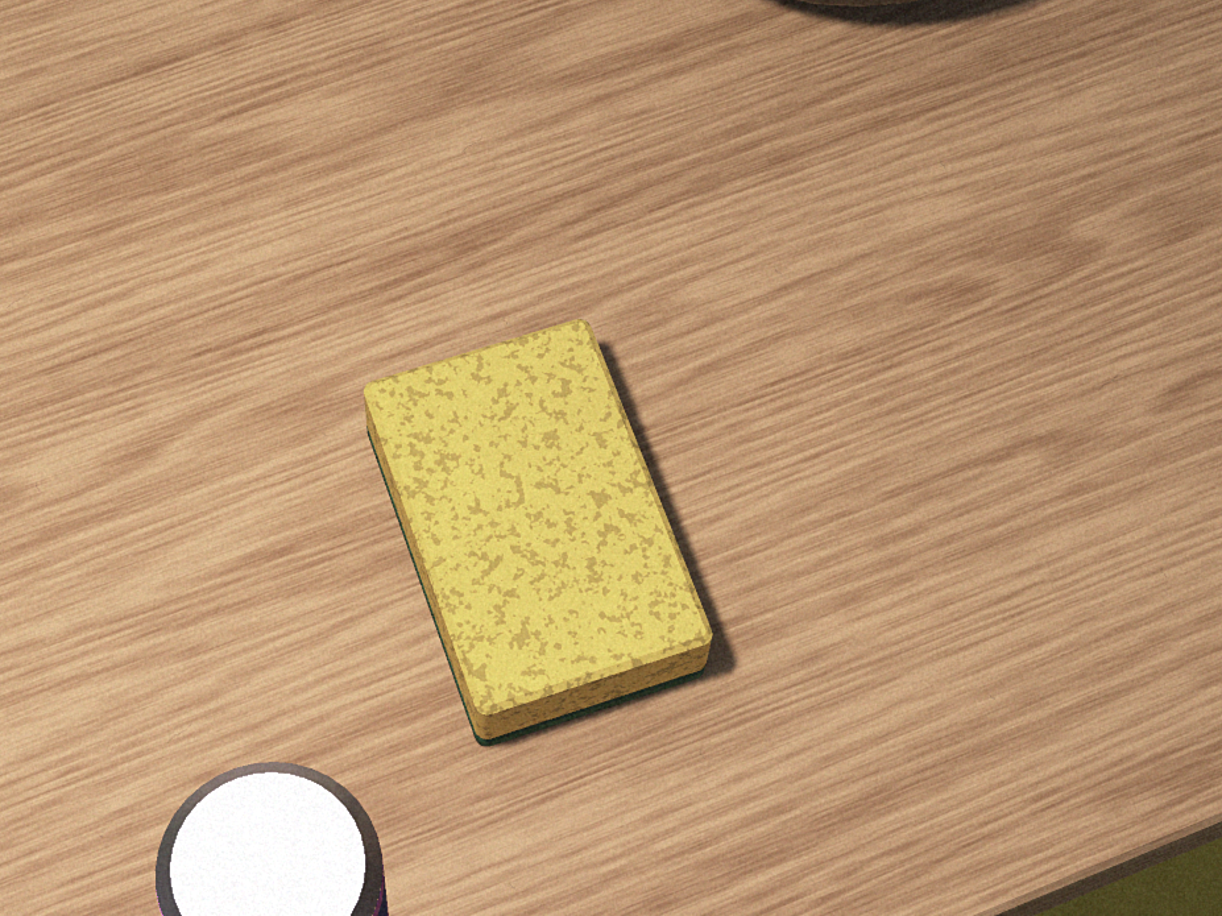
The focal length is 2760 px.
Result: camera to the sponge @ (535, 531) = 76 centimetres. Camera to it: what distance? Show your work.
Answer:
Depth = 76.0 cm (from the question)
No estimate is needed, so the answer is 76.0 cm.
